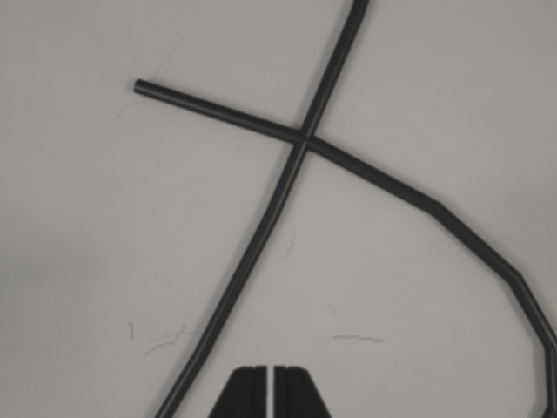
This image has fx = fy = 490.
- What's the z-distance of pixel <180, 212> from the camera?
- Maybe 157mm.
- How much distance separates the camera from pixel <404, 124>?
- I'd say 152mm.
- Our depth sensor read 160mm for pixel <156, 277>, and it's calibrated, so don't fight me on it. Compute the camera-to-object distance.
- Using the given value, 160mm.
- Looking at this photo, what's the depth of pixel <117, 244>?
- The camera is 161mm from pixel <117, 244>.
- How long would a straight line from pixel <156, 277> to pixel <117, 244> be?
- Straight line: 17mm.
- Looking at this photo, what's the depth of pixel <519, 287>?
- Depth: 146mm.
